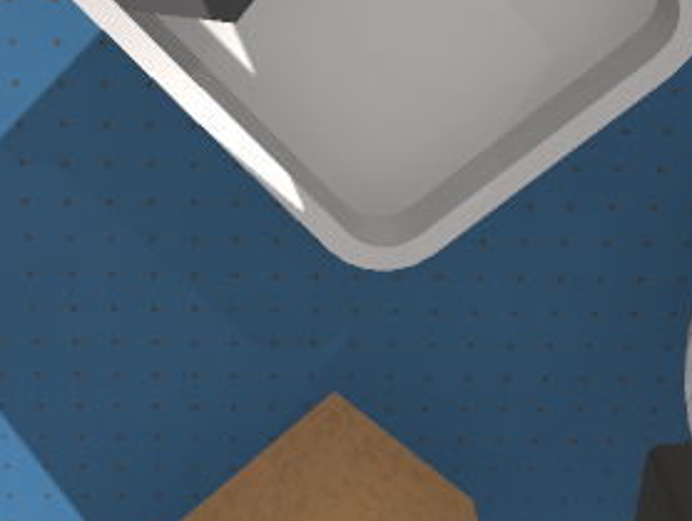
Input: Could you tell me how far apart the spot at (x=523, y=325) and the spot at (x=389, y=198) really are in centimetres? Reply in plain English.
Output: That's roughly 4.3 cm.
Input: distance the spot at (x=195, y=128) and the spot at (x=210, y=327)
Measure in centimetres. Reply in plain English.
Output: Around 4.4 cm, point to point.
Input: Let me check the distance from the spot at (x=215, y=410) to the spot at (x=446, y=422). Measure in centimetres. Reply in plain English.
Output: 4.9 cm or so.
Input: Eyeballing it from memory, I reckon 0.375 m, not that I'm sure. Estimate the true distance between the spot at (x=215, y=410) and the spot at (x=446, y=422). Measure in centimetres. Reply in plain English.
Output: It's about 4.9 cm.
